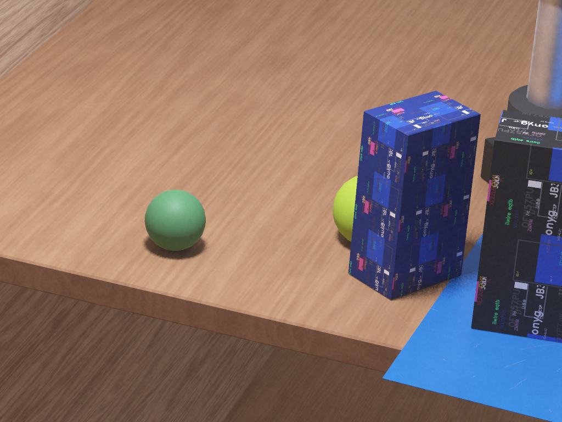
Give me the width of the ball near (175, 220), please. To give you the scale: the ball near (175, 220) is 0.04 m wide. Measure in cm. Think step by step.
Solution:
Physical size ≈ 4.0 cm, as given
No estimate is needed, so the answer is 4.0 cm.
